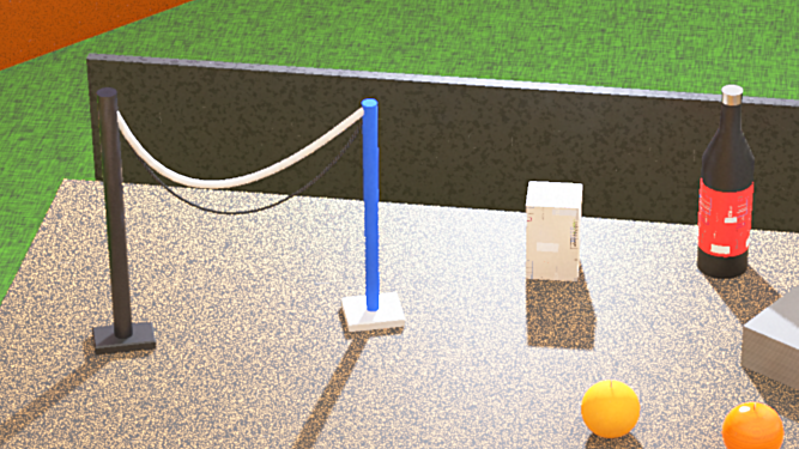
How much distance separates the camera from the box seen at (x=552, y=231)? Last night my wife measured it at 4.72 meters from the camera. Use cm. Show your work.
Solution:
Depth = 472.0 cm (as stated)
So the depth is 472.0 cm.
